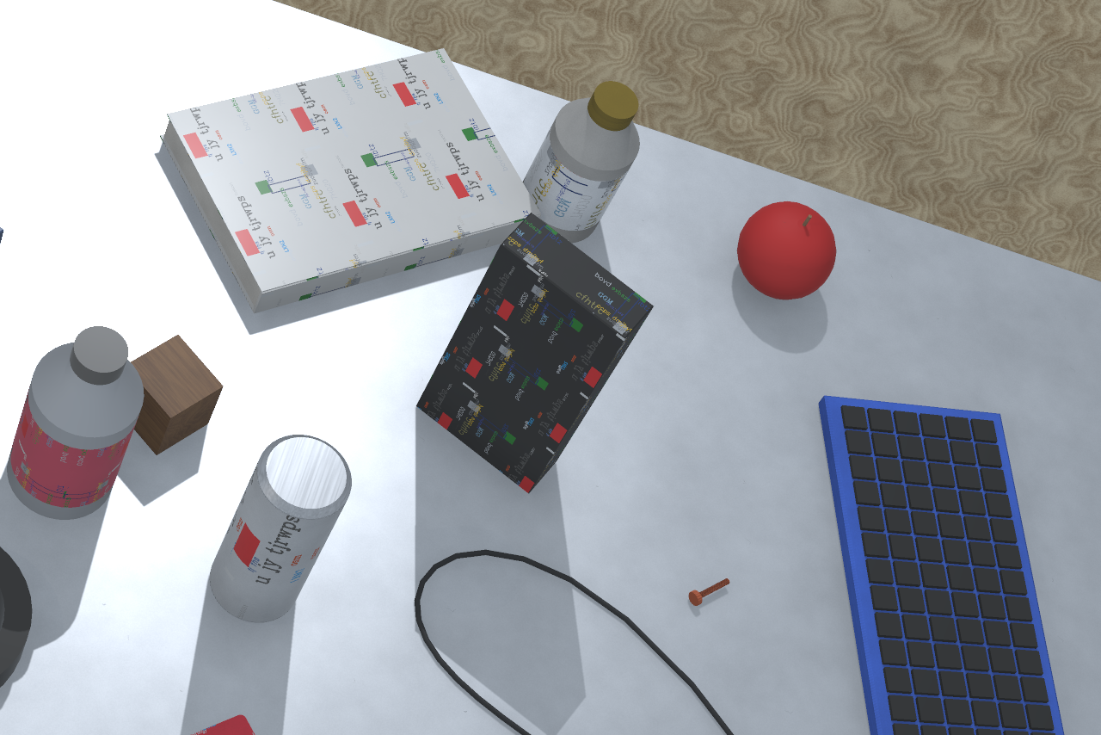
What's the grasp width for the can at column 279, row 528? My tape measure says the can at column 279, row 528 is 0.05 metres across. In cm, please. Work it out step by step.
True size ≈ 5.0 cm (from the question)
So the width is 5.0 cm.
